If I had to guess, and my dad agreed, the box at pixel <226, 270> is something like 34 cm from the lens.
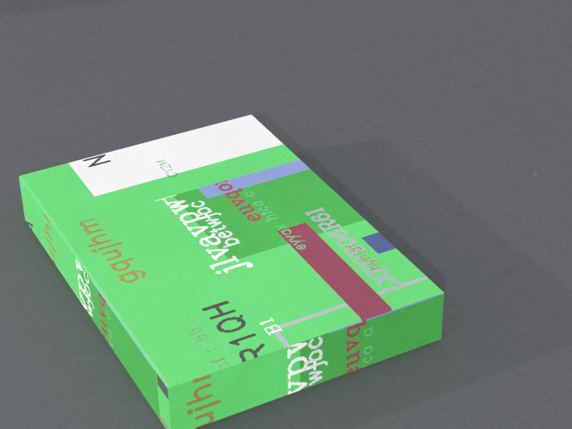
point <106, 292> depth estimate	42.4 cm.
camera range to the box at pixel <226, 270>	43.3 cm.
